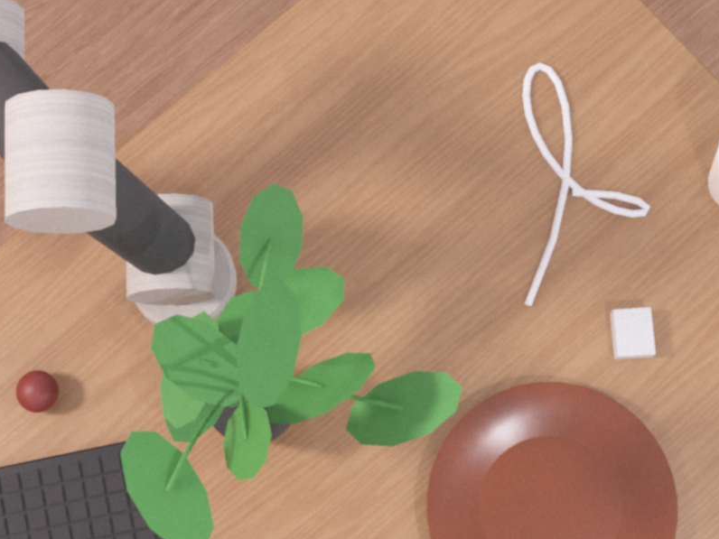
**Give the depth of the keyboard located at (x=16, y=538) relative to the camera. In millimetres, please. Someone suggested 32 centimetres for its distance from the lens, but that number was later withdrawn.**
I'd estimate 1475 millimetres.

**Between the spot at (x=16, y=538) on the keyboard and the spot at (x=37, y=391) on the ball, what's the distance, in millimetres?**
About 136 millimetres apart.

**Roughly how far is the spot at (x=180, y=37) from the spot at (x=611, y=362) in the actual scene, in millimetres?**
About 1145 millimetres apart.

